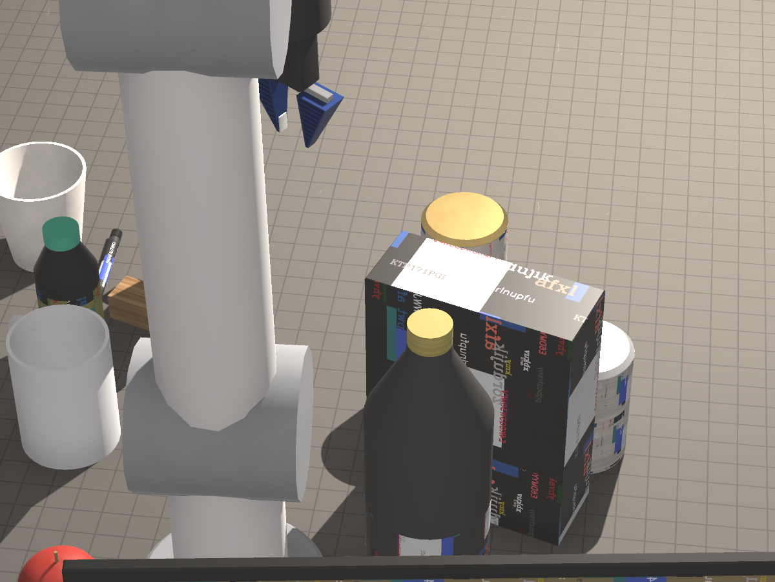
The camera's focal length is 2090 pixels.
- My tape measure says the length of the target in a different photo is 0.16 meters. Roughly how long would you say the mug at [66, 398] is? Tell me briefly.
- I make the mug at [66, 398] about 0.13 meters.
